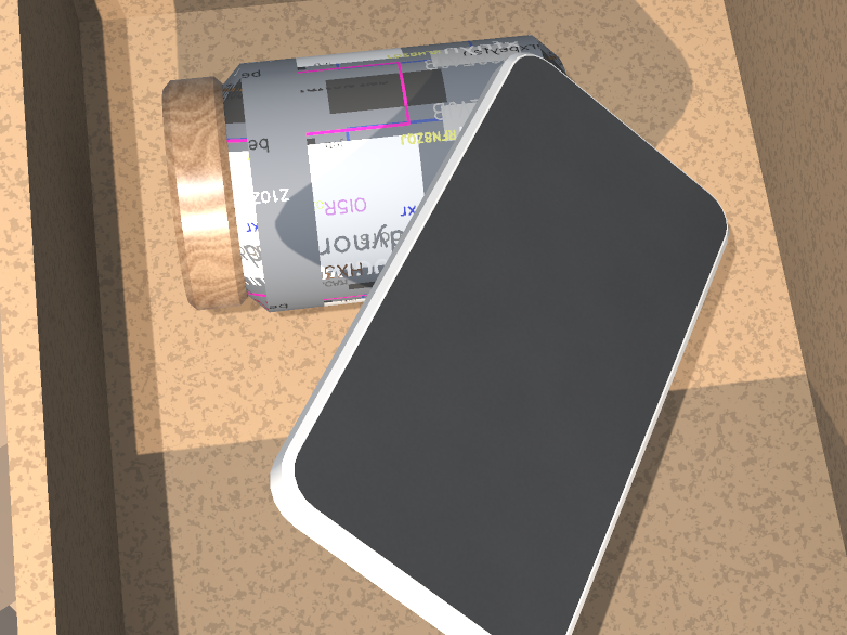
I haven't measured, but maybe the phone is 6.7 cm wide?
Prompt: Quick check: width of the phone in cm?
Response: The span of the phone from edge to edge is 7.3 cm.

